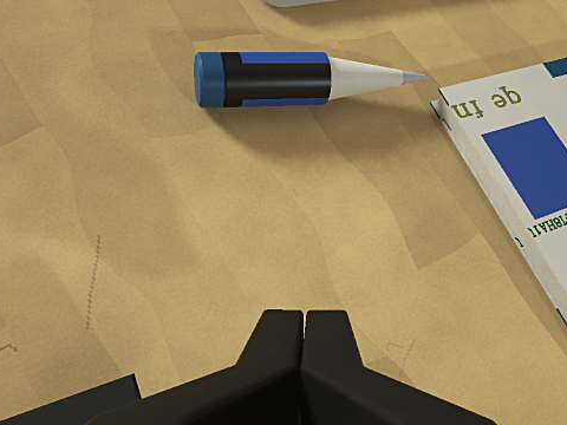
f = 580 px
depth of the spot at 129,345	16 centimeters
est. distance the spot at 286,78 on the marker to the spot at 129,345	10 centimeters
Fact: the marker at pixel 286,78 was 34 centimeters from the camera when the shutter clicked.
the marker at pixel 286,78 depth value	34 centimeters
